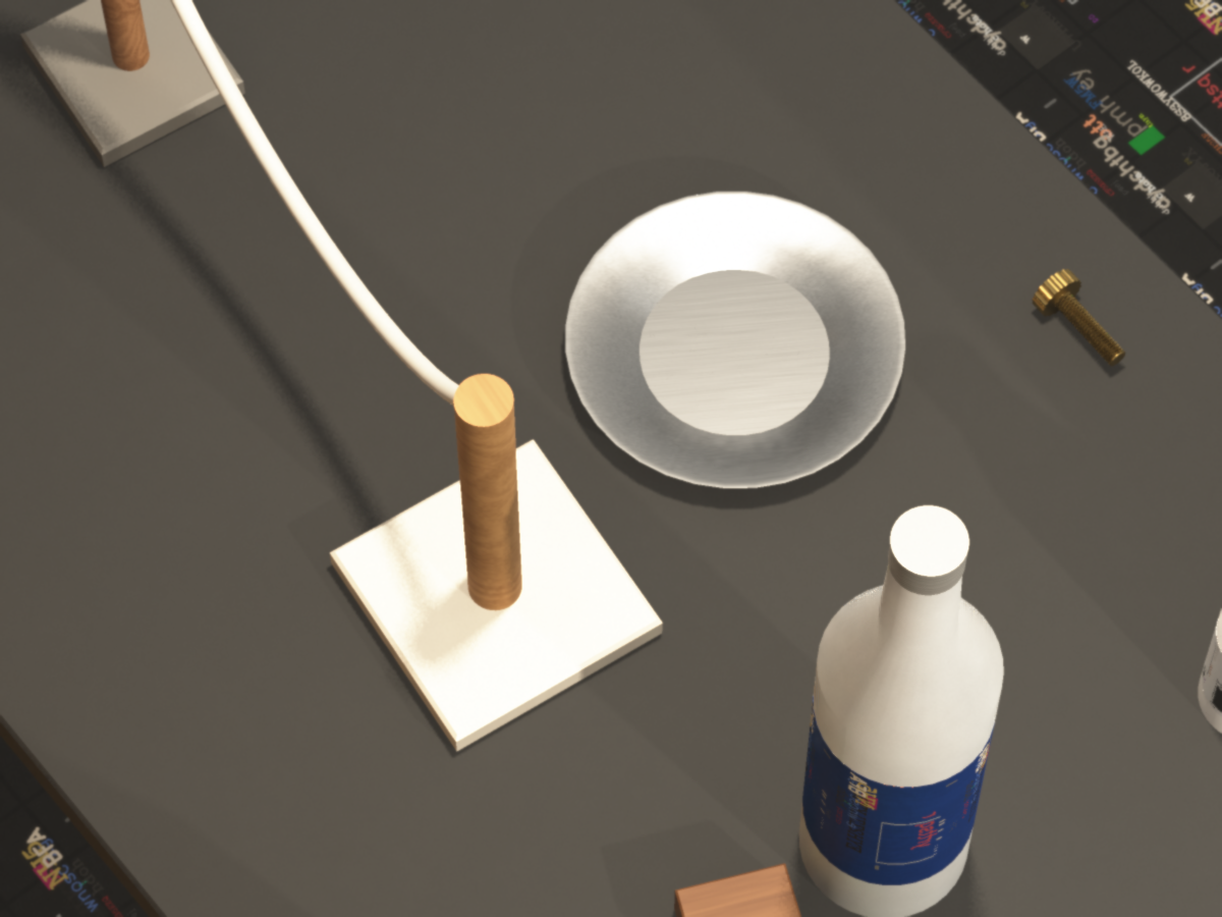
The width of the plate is 16 centimetres.
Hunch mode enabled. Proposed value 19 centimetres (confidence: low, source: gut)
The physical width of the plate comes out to 16 centimetres.
